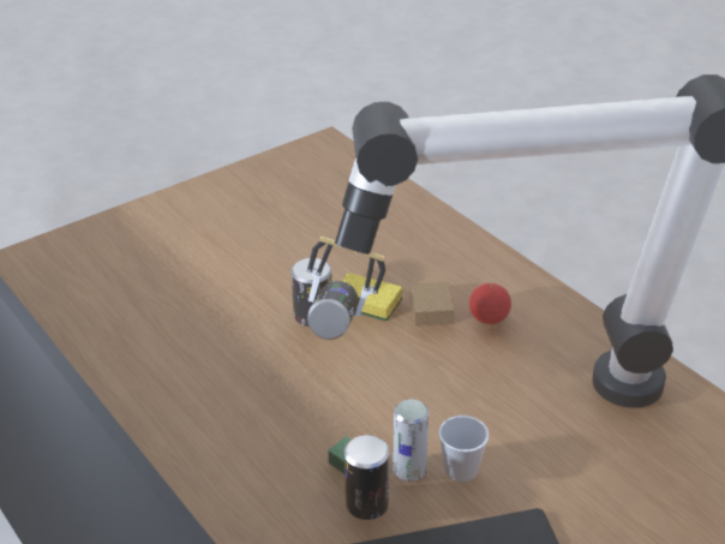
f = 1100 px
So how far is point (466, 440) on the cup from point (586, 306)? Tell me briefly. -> approx 46 centimetres
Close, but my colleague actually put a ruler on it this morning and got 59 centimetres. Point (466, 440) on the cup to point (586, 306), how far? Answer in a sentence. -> It comes to 59 centimetres.
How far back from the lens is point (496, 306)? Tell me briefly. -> 254 centimetres.
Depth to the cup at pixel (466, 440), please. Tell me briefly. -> Depth: 223 centimetres.
